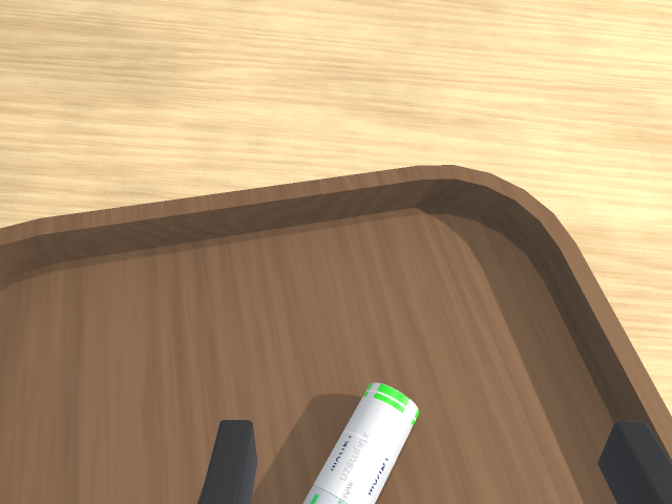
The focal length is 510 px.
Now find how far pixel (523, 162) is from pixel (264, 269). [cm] Around 13.4 centimetres, point to point.
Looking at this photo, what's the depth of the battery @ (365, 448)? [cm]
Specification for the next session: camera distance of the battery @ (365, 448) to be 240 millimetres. 14.9 centimetres, roughly.
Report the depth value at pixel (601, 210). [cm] 22.8 centimetres.
